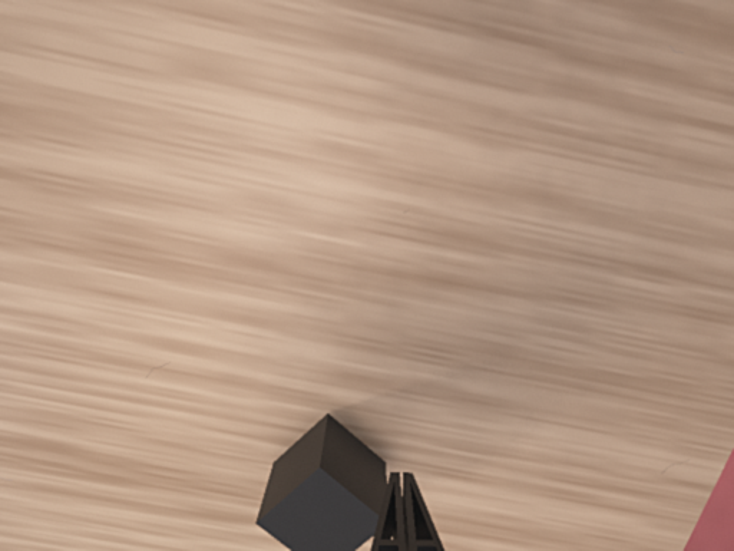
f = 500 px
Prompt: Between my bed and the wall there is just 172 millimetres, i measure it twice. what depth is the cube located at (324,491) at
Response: 173 millimetres

